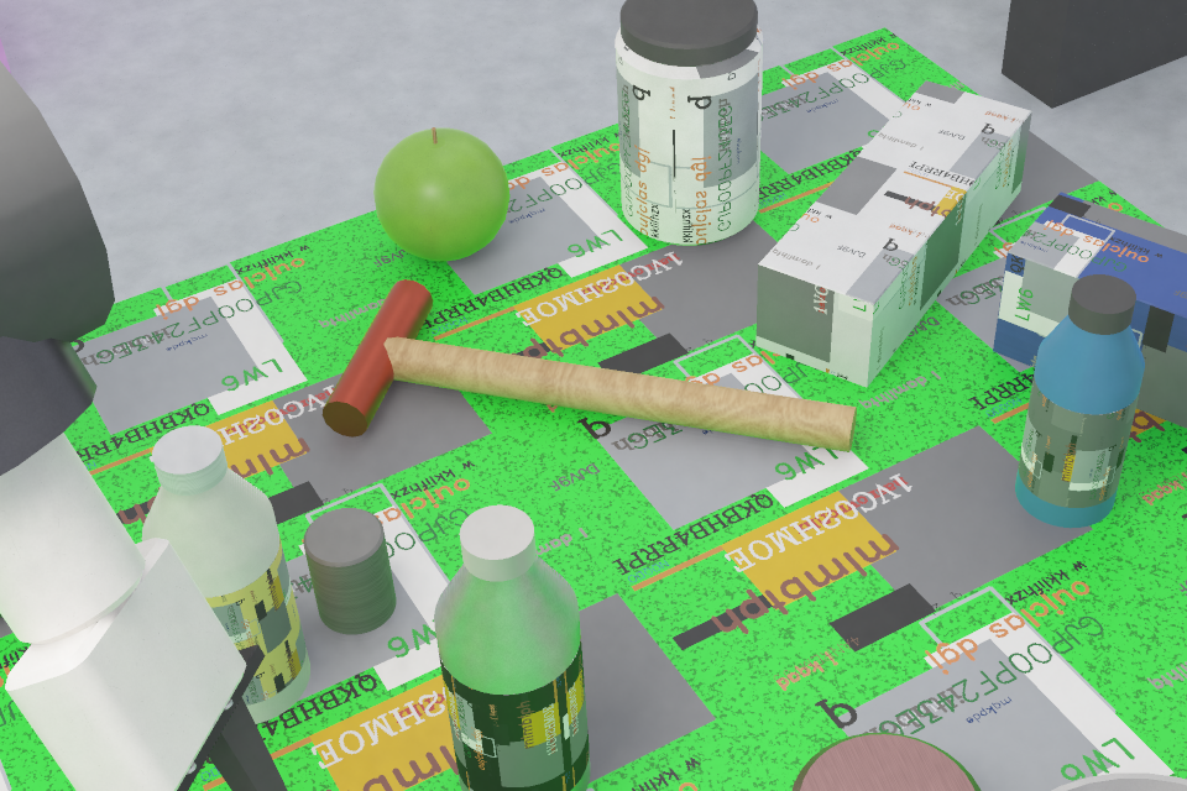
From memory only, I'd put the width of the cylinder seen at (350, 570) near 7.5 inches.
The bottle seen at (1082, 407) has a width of 2 inches.
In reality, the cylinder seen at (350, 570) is 1.5 inches wide.
